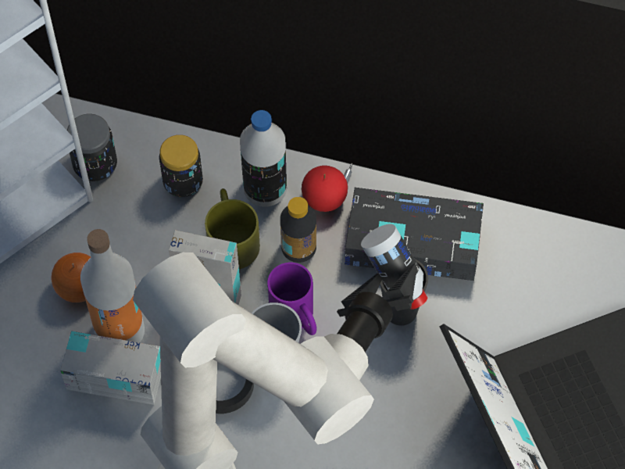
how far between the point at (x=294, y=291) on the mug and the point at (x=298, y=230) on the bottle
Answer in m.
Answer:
~0.11 m
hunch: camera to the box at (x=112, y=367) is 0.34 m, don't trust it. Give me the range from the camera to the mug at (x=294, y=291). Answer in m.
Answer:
~2.72 m
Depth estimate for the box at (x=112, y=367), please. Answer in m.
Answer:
~2.58 m
